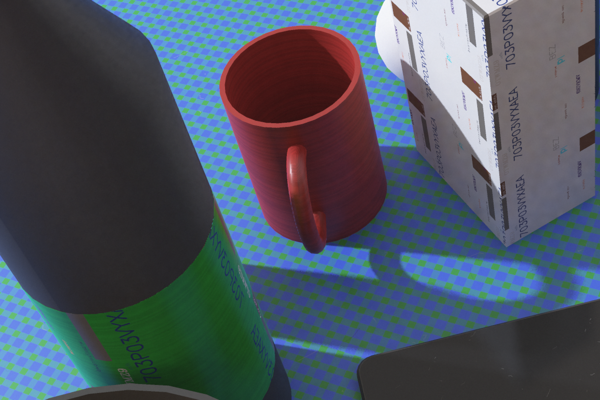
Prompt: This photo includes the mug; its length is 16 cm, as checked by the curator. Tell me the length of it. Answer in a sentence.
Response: Along its longest axis, the mug measures 16 cm.

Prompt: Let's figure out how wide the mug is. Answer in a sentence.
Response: The mug has a width of 9.6 cm.

